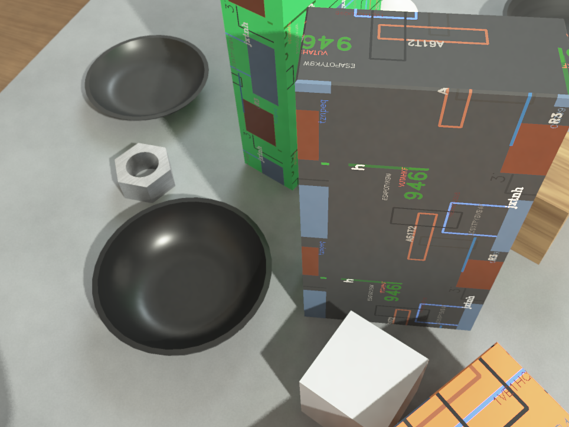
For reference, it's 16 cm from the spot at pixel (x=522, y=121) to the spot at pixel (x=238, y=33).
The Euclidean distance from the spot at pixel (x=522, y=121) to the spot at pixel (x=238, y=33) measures 16 cm.
